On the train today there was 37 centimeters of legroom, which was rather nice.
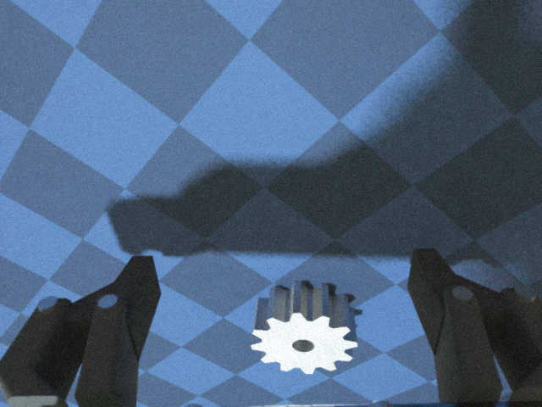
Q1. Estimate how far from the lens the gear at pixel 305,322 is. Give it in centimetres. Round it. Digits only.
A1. 14

